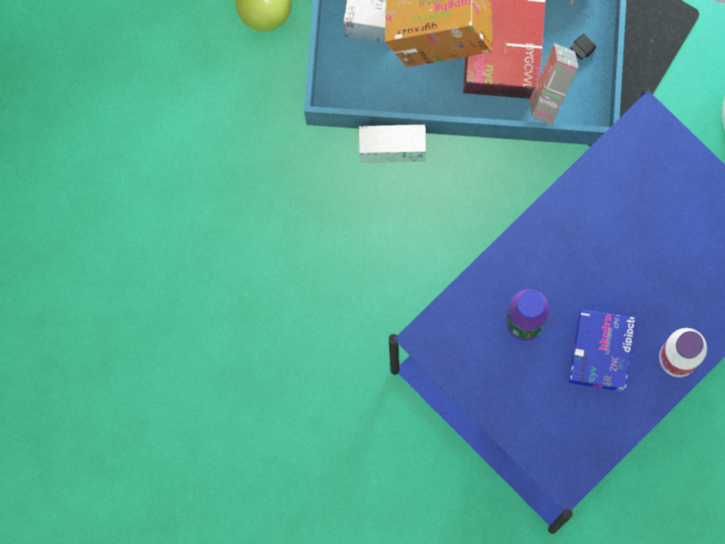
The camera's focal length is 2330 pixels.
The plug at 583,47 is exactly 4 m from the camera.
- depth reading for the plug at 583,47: 4 m
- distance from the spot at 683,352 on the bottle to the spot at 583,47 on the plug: 0.8 m
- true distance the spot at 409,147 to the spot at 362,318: 0.3 m
